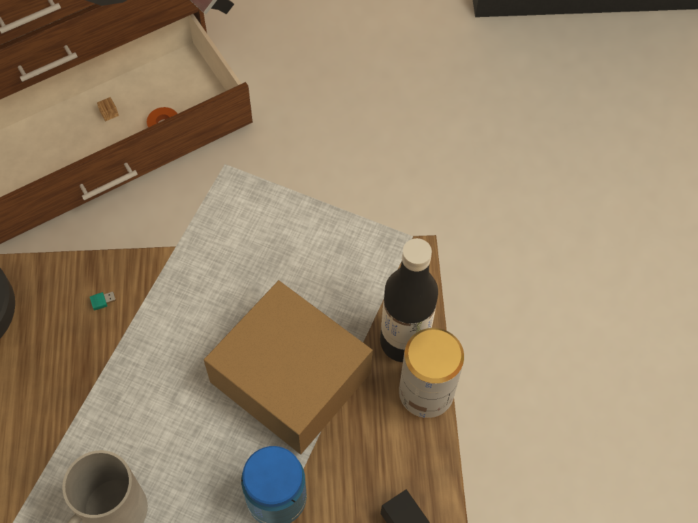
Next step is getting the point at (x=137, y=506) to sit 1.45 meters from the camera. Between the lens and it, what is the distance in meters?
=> 1.13 meters
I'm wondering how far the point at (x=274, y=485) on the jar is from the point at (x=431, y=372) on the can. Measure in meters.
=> 0.21 meters
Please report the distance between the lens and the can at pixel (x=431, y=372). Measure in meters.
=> 1.14 meters
